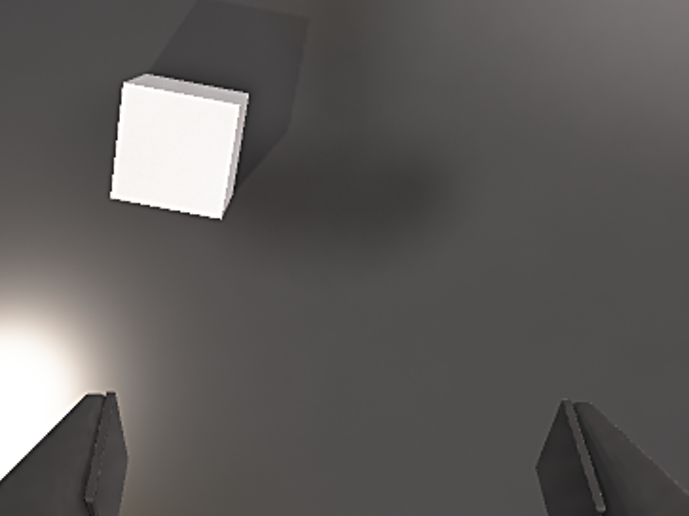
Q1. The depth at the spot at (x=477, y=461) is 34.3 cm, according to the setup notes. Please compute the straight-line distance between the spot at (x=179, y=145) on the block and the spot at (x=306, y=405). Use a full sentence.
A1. The direct distance between the spot at (x=179, y=145) on the block and the spot at (x=306, y=405) works out to 12.5 cm.

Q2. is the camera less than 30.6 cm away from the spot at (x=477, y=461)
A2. No

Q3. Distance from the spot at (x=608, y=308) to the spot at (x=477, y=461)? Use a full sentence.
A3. As the crow flies, the spot at (x=477, y=461) to the spot at (x=608, y=308) is 8.1 cm.

